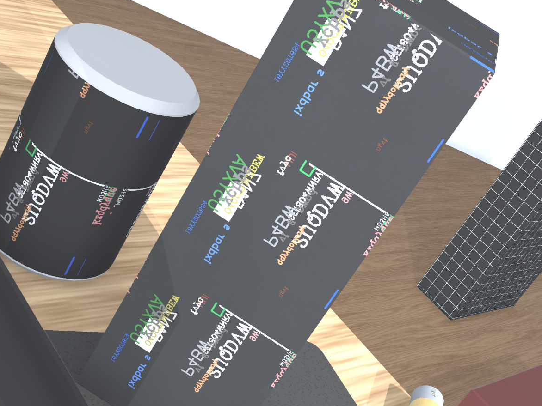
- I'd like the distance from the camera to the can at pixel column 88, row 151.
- around 16.1in
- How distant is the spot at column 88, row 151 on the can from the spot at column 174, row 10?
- around 135.1in
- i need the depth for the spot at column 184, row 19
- around 148.1in
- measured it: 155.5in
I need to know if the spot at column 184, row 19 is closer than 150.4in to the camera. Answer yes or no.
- no
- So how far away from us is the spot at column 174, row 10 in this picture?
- around 154.4in
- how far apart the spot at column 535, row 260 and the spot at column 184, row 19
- around 72.6in
